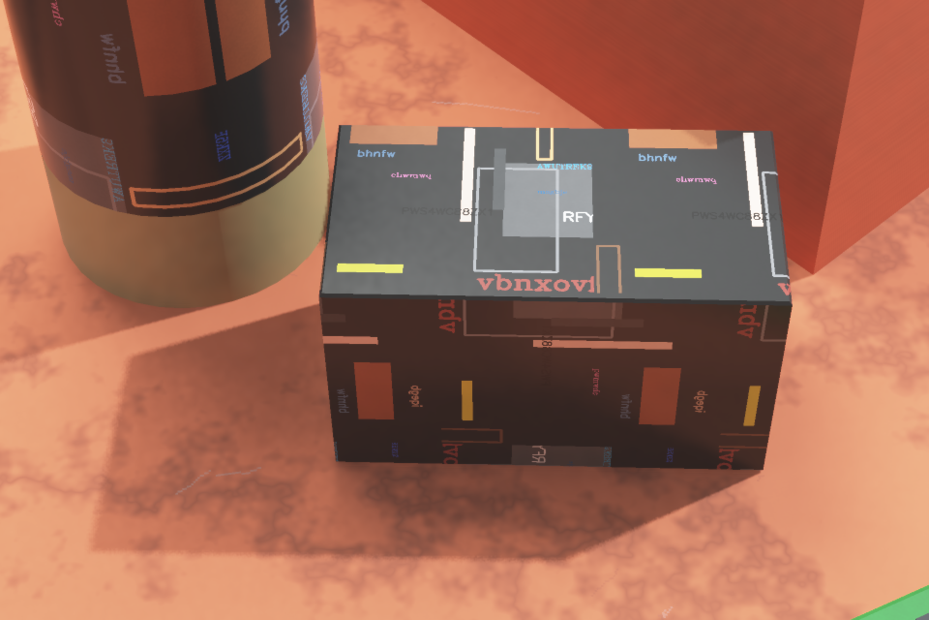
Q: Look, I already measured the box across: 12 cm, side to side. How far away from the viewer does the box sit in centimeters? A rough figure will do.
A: 47 cm
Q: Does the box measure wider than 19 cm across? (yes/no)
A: no
